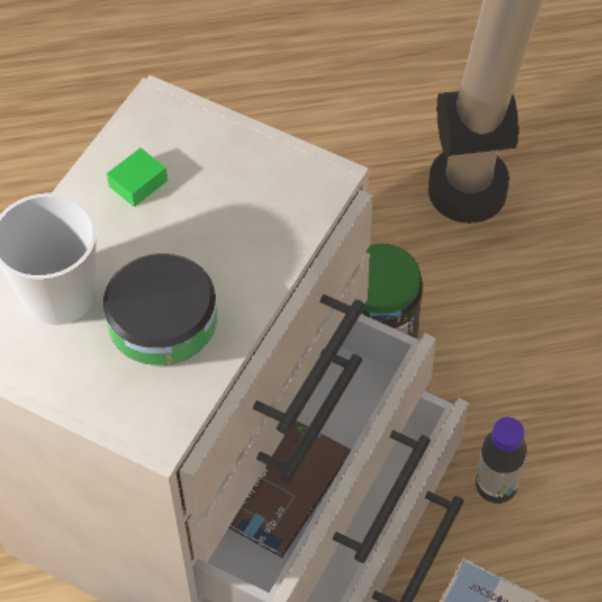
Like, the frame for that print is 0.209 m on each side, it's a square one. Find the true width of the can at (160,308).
0.084 m
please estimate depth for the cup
1.186 m
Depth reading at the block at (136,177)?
1.24 m
